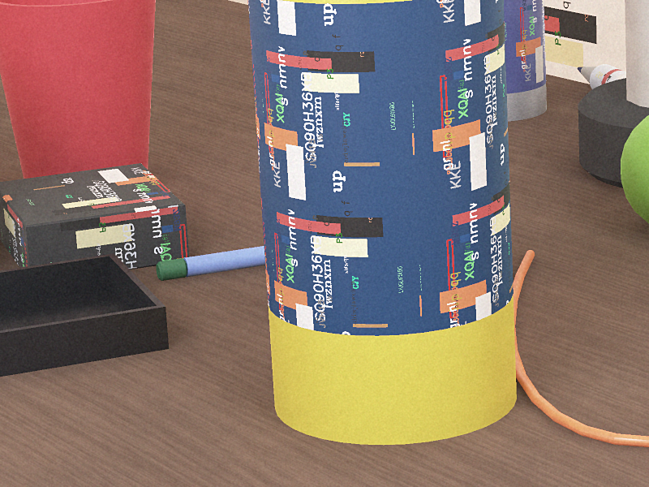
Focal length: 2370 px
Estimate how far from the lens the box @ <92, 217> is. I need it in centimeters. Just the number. 102.2
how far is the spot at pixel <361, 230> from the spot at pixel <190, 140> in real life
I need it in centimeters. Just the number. 46.3
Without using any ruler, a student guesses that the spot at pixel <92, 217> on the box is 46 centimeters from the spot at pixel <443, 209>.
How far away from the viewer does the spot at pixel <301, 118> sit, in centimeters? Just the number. 79.6
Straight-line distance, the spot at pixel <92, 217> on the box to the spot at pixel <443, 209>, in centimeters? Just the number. 26.3
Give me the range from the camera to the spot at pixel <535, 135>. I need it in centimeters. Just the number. 122.1
